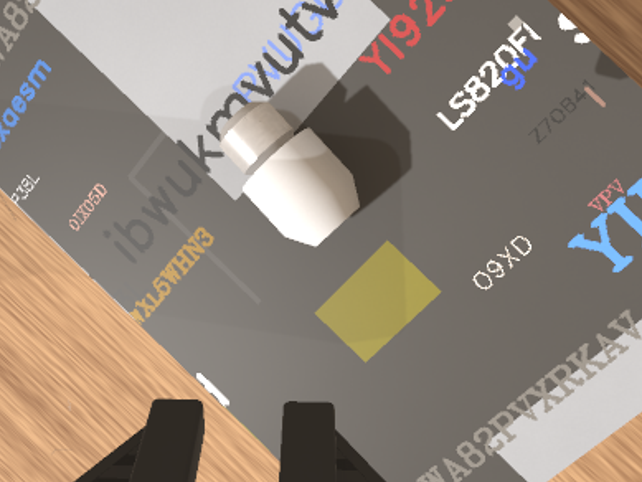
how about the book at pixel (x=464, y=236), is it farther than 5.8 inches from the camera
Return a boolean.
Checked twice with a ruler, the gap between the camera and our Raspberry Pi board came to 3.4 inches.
true
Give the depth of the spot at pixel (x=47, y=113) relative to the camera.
around 8.2 inches
